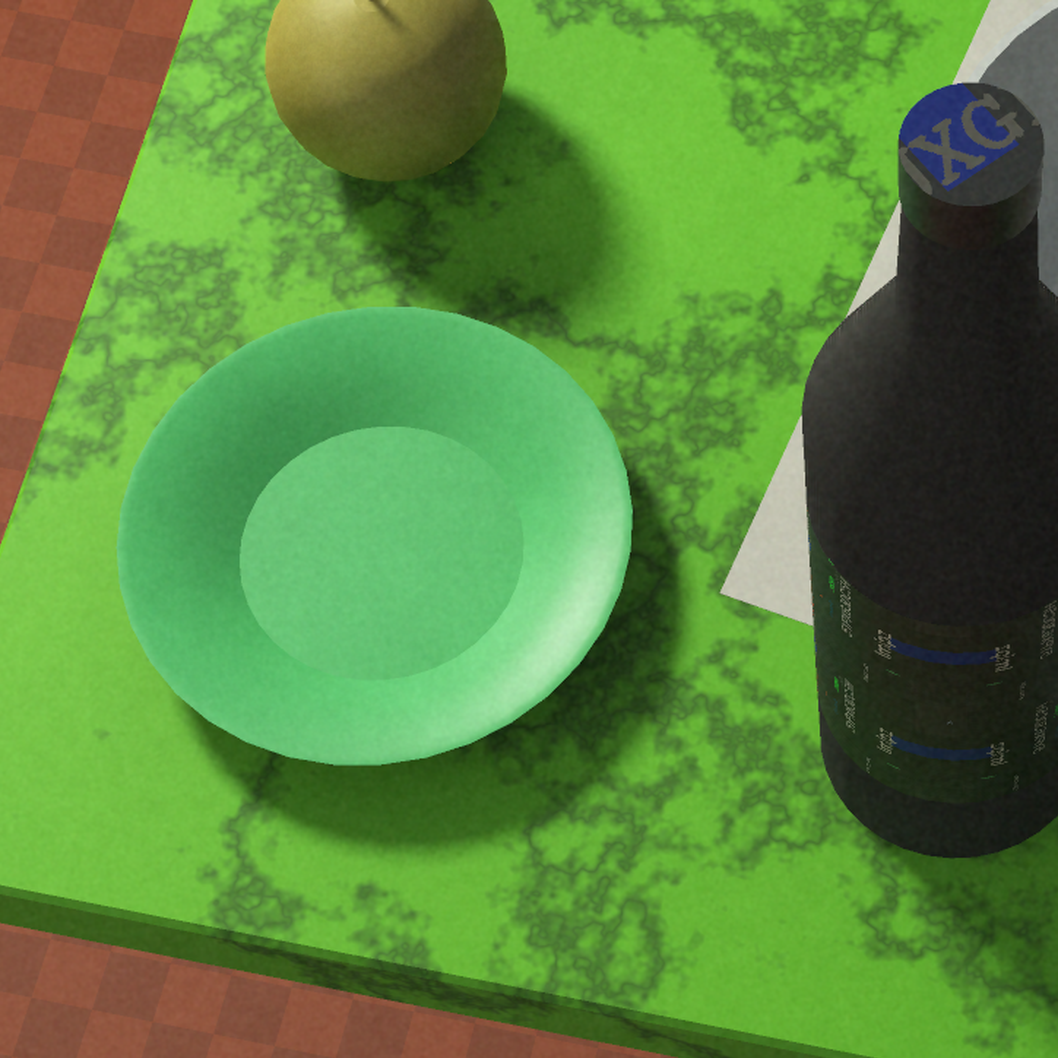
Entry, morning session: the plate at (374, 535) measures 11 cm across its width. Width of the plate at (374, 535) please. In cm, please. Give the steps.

Actual span = 11.0 cm (given)
There's nothing to calculate: the width is 11.0 cm.
